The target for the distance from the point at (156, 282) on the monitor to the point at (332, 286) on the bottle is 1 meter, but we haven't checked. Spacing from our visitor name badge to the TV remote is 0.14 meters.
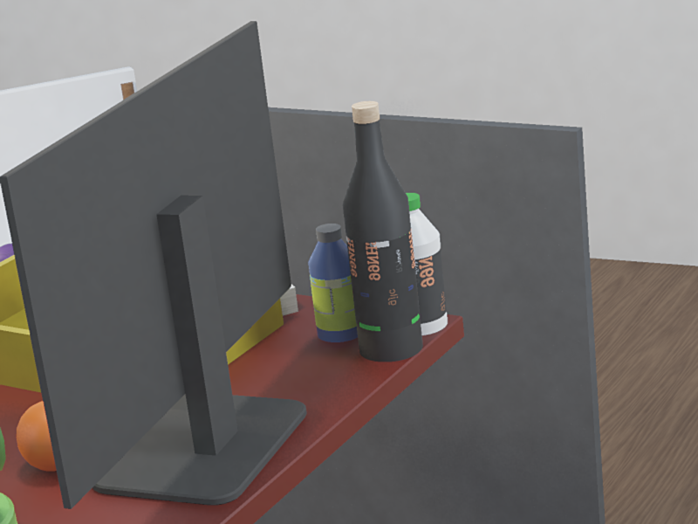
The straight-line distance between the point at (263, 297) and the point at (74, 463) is 0.4 meters.
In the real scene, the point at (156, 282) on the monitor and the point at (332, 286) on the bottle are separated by 0.4 meters, point to point.
